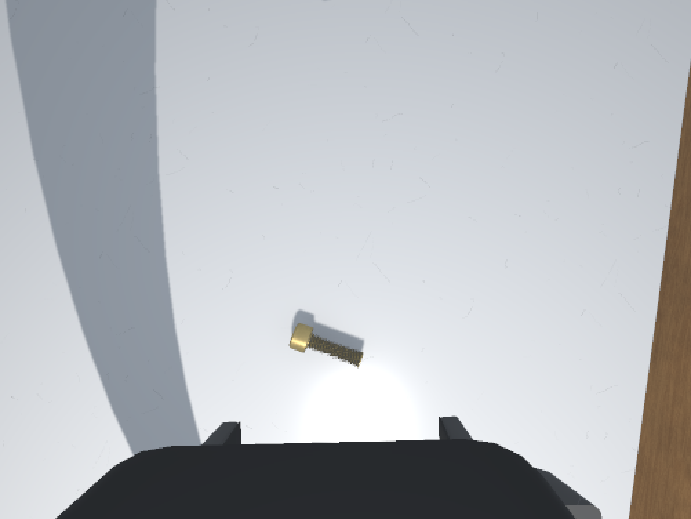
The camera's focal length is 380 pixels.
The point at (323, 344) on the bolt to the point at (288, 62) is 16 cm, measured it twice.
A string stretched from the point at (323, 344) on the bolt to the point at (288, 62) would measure 16 cm.
